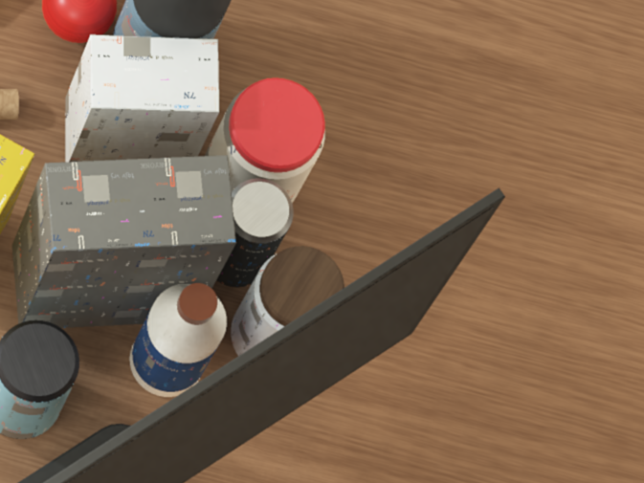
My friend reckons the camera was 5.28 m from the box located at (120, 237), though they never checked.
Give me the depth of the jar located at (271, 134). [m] 4.35
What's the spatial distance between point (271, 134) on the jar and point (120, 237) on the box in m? 0.19
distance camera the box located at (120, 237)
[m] 4.22
